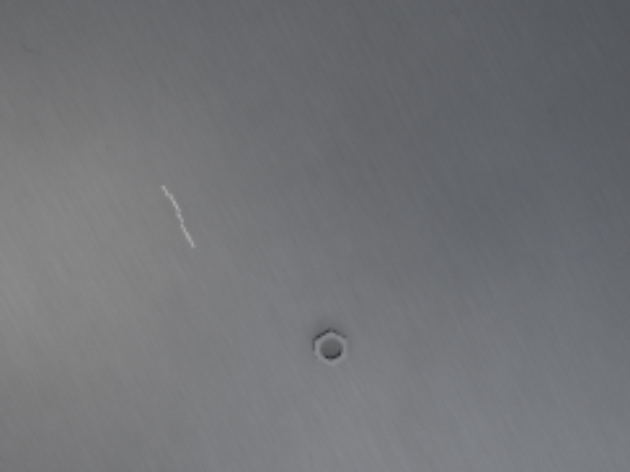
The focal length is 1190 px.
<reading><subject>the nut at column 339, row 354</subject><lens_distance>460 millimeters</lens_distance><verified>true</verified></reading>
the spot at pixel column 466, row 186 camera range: 463 millimeters
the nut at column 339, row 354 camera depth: 460 millimeters
